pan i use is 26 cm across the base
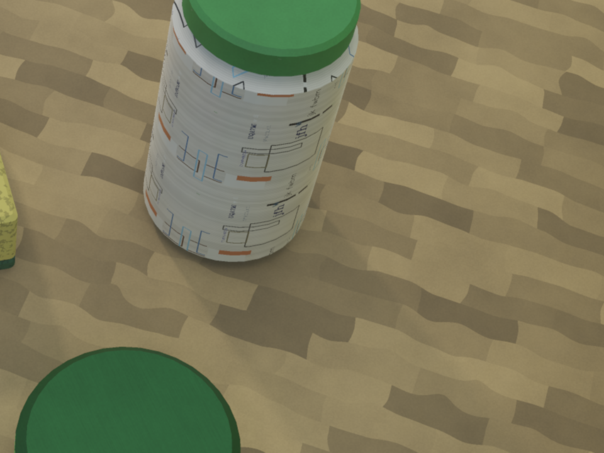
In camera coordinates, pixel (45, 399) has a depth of 56 cm.
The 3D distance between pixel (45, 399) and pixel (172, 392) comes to 5 cm.
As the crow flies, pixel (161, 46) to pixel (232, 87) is 17 cm.
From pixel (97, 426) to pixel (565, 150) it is 29 cm.
